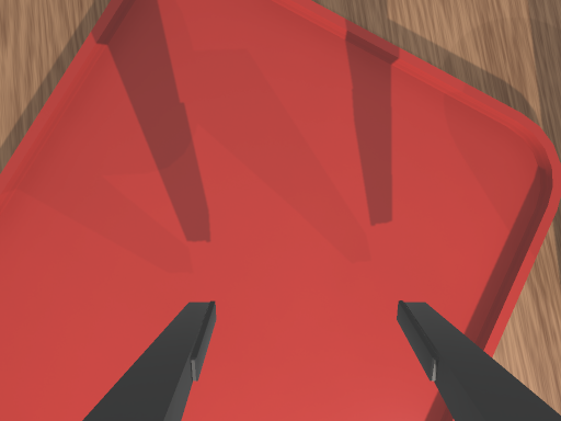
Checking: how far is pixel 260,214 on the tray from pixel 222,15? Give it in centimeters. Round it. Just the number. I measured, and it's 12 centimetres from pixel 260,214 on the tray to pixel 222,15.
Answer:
12
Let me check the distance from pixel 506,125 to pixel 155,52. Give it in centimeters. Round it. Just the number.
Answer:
21
